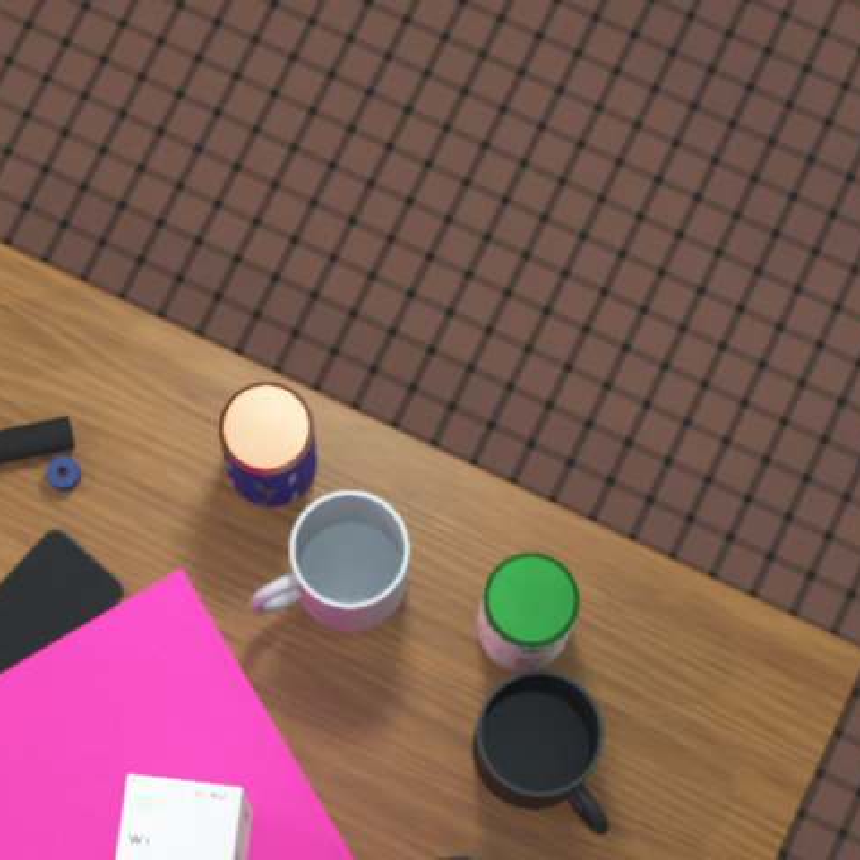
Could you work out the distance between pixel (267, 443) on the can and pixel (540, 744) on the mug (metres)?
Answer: about 0.3 m
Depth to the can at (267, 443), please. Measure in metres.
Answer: about 2.03 m
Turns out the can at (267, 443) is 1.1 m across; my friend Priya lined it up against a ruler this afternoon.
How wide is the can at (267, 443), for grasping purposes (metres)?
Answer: It looks closer to 0.06 m, so I'd double-check that 1.1 m.
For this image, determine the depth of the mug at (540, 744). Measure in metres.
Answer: about 2.1 m
